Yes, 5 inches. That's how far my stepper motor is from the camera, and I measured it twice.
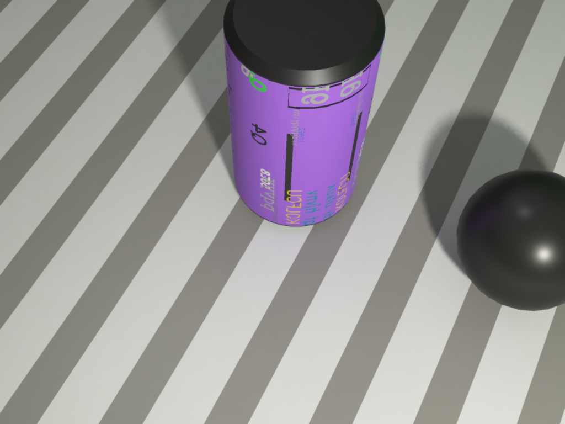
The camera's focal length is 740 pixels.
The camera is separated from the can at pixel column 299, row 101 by 12 inches.
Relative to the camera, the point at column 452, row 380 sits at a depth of 14 inches.
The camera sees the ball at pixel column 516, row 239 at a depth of 13 inches.
